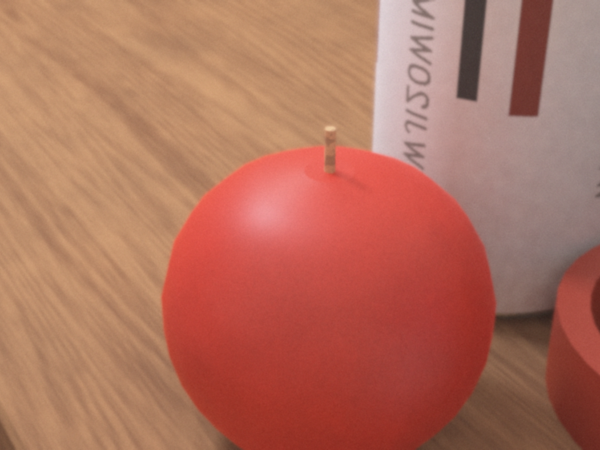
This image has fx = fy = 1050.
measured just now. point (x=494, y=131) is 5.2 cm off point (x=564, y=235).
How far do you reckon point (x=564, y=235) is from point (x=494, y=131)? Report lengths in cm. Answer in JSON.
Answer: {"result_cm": 5.2}
